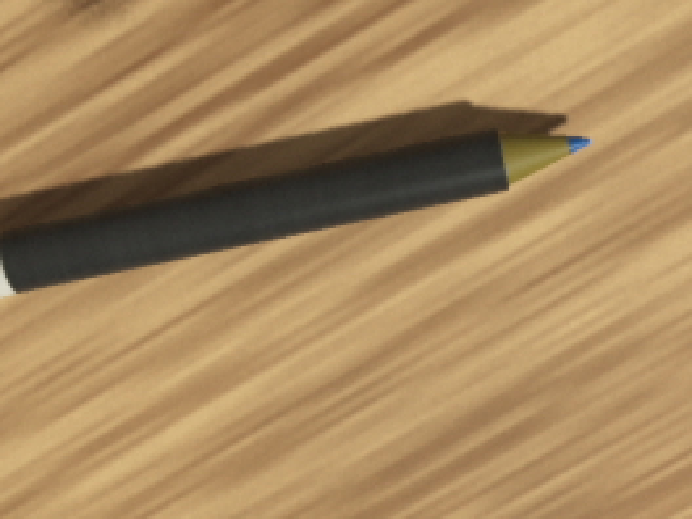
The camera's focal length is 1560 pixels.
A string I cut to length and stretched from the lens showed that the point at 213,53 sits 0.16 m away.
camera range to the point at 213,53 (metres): 0.16
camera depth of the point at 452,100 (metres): 0.16
